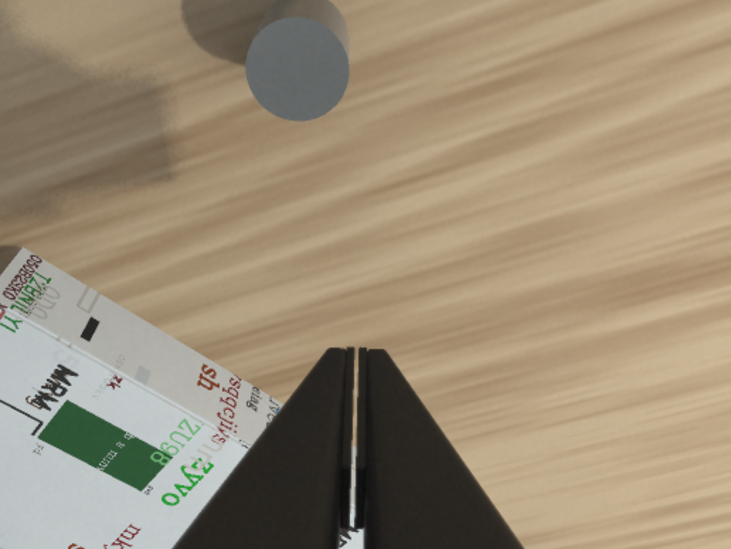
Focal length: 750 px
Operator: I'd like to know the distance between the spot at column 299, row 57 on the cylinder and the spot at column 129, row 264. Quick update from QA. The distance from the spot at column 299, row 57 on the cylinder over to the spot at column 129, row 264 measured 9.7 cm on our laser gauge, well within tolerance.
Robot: 9.7 cm
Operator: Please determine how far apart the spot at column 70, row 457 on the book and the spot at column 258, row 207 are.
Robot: ~9.9 cm
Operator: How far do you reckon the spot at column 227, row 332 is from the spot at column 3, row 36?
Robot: ~10.8 cm
